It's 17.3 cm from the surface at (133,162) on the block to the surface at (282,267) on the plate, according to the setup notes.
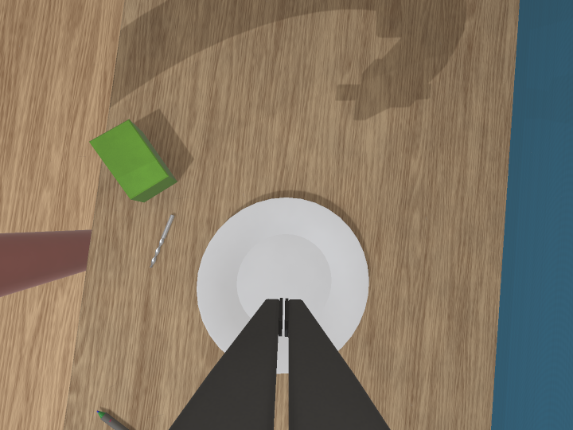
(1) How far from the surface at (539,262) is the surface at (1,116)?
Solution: 116 cm
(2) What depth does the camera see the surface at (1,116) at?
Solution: 67 cm
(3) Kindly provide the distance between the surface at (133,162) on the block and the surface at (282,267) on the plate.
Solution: 17.3 cm
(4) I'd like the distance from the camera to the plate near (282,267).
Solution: 29.1 cm
